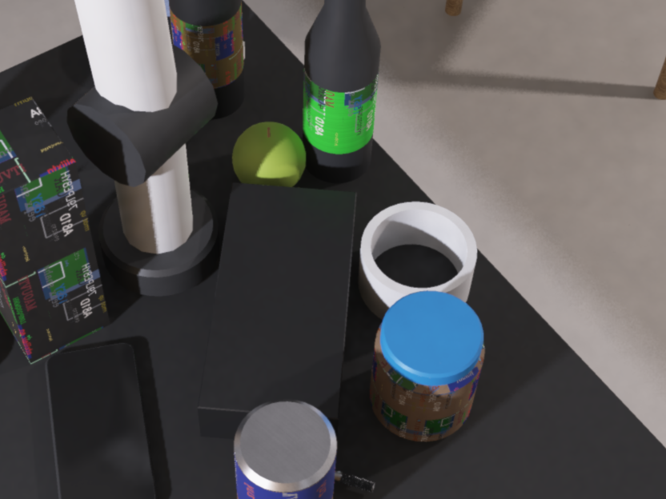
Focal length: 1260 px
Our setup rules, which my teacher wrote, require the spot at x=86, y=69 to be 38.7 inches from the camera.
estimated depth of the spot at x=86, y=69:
45.3 inches
